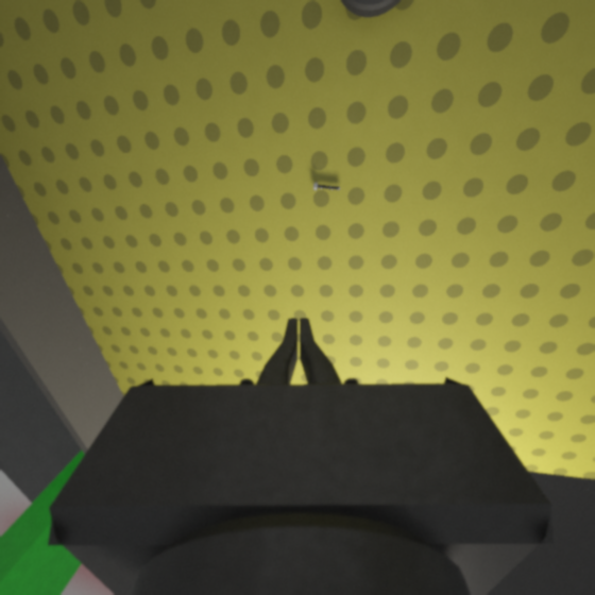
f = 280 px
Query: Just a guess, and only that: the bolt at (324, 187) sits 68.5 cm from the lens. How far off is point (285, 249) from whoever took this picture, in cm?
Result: Around 43.9 cm.
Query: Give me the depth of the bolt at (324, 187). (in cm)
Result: Around 37.9 cm.
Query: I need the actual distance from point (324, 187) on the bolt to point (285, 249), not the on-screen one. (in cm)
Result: Around 11.1 cm.
